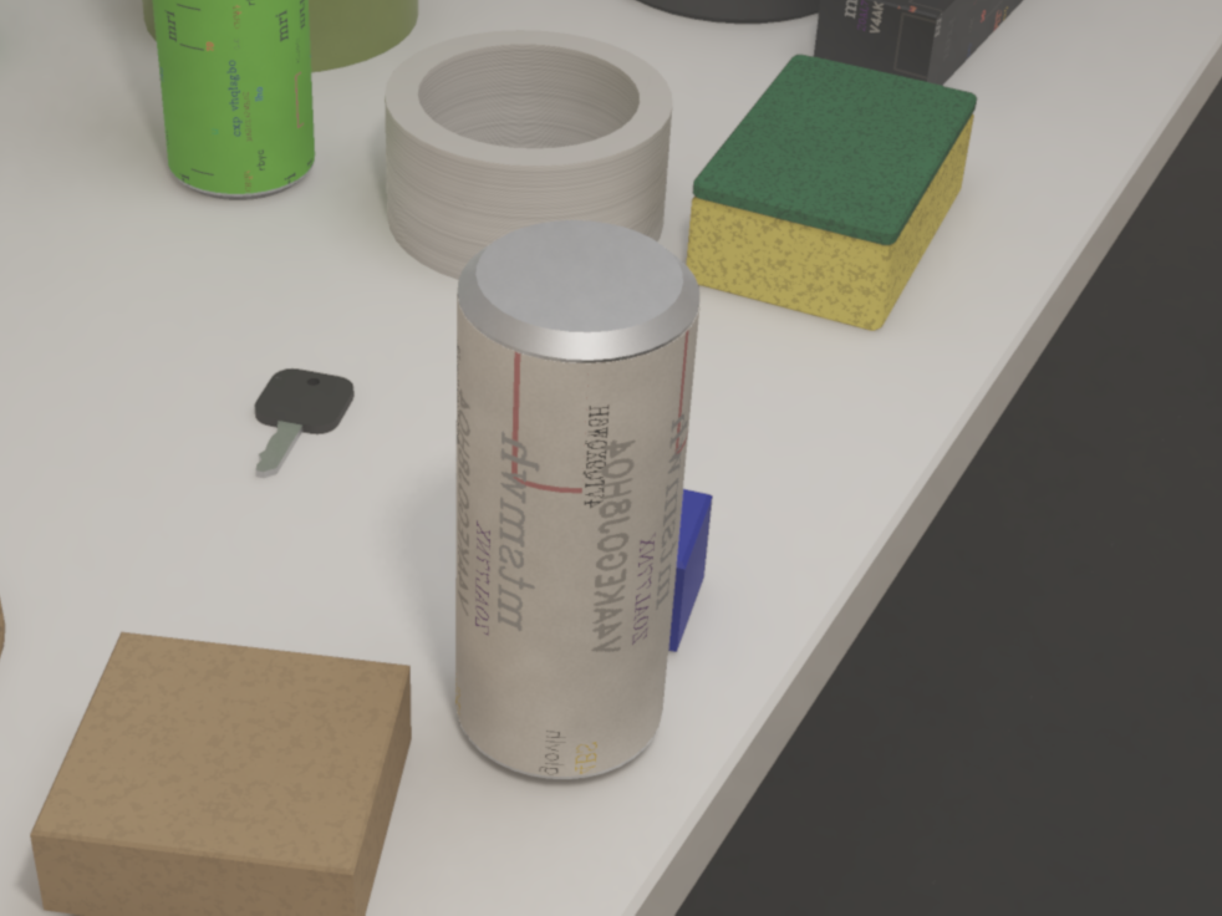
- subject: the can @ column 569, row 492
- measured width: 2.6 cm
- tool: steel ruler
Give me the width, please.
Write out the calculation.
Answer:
Real size = 2.6 cm (as stated)
There's nothing to calculate: the width is 2.6 cm.
